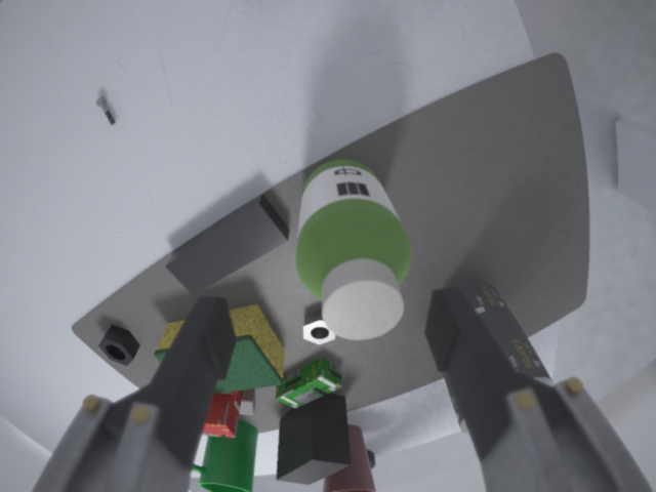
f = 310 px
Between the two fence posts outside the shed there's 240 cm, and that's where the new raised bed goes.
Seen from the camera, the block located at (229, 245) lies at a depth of 19.9 cm.
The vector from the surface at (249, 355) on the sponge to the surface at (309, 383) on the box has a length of 7.9 cm.
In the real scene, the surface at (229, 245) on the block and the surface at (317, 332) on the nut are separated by 11.1 cm, point to point.
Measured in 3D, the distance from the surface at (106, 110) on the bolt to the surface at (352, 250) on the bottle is 18.6 cm.
